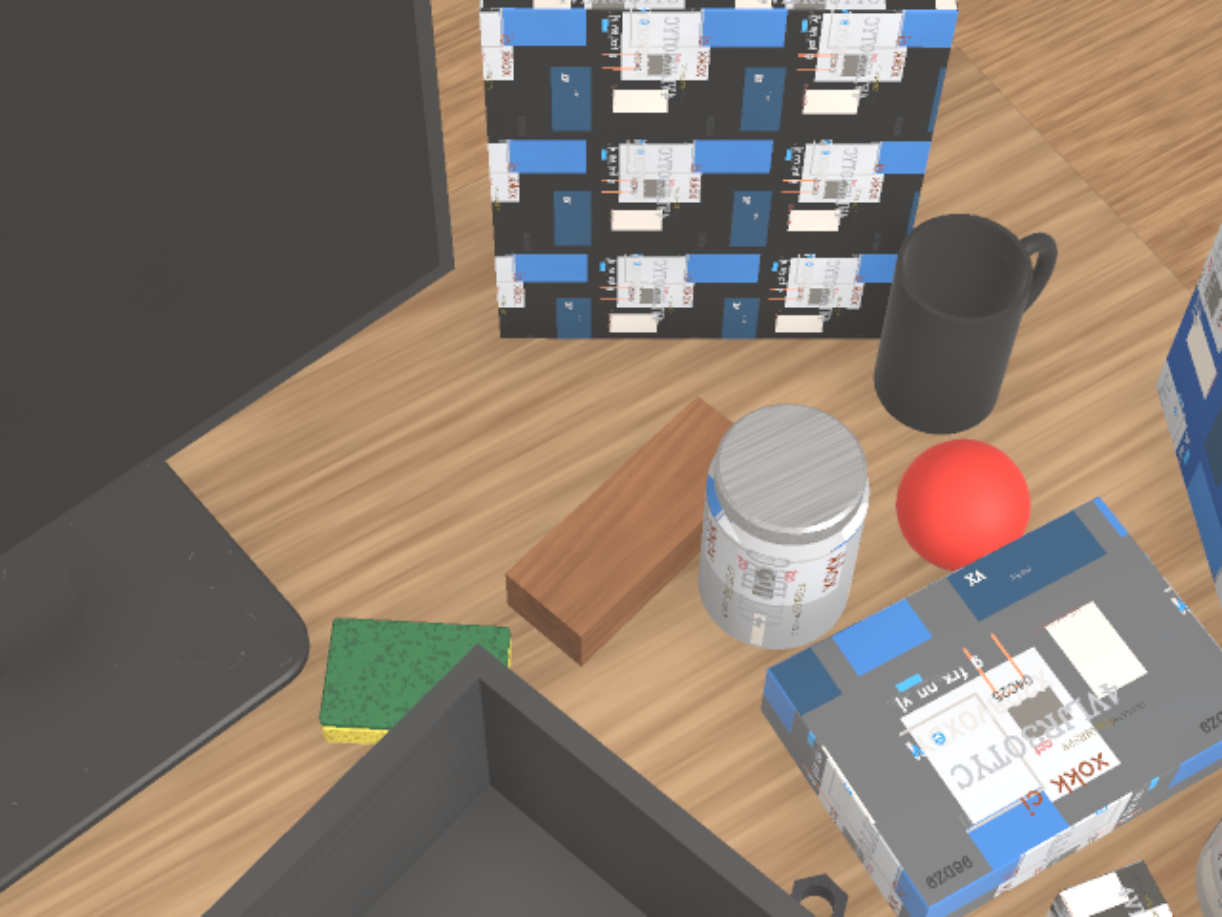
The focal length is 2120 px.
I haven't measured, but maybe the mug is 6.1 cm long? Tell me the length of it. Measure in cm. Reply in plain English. 11.8 cm or so.
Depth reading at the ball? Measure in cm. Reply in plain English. Approximately 103 cm.
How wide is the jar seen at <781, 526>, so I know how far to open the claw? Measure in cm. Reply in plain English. 7.4 cm
